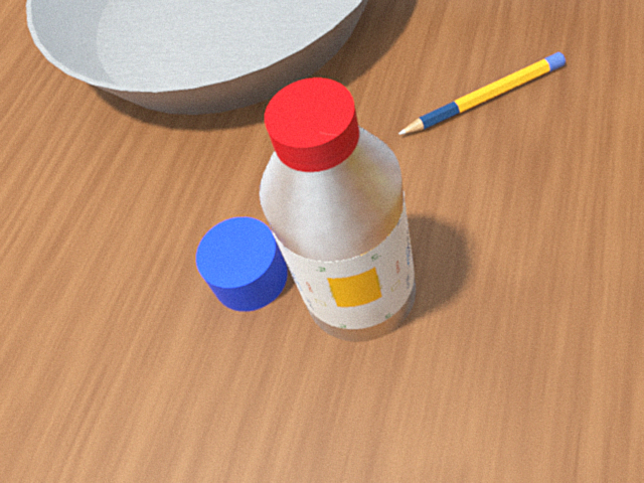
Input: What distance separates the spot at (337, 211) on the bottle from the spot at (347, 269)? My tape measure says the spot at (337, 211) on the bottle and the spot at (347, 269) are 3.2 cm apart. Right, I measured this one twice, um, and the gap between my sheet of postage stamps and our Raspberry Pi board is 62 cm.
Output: 3.2 cm
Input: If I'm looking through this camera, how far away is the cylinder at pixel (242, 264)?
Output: approx. 32.6 cm
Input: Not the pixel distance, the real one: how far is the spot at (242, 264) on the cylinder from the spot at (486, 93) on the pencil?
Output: approx. 17.5 cm
